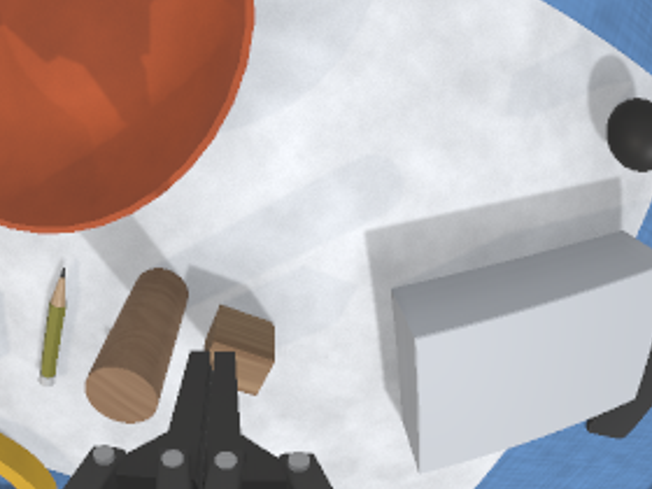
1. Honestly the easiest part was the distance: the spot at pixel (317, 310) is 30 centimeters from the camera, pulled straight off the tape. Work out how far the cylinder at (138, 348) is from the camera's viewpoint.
The depth is 20 centimeters.
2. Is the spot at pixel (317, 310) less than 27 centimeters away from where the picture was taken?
No.
